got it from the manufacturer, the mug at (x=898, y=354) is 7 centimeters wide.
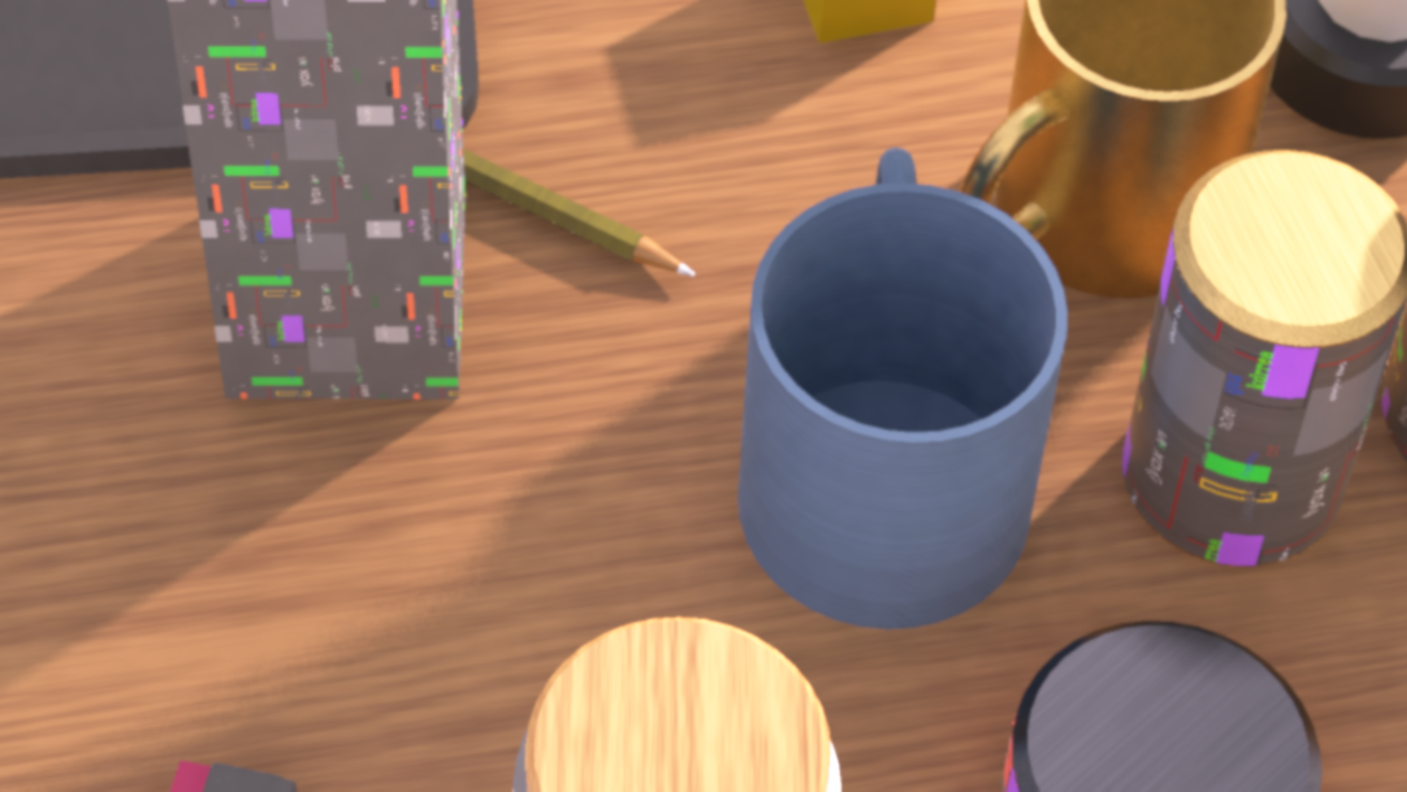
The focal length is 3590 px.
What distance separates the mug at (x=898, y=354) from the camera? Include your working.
Actual span ~ 7.0 cm (given)
Endpoints: (747, 361), (1048, 419)
Apparent span = sqrt((1048 - 747)**2 + (419 - 361)**2) = 307 px
Distance = focal length * actual span / apparent span = 3590 * 7.0 / 307 = 81.9 cm
